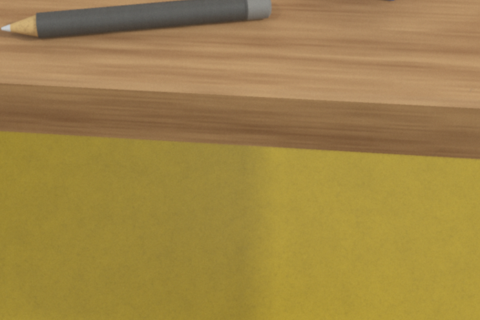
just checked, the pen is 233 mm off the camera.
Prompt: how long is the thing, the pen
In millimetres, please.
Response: around 92 mm

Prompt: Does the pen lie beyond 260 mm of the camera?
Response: no

